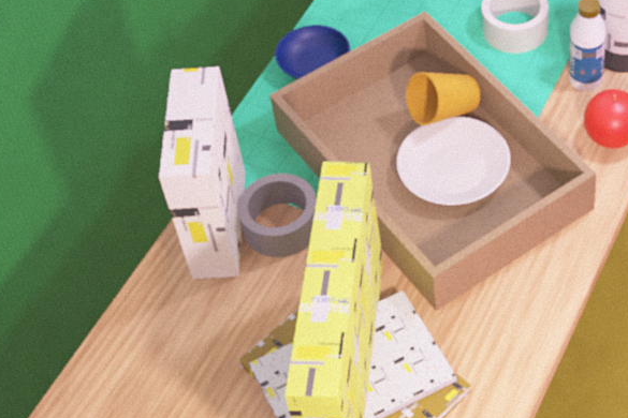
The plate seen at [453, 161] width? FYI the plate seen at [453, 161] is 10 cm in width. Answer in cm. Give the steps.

Real span ≈ 10.0 cm (your figure)
So the width is 10.0 cm.
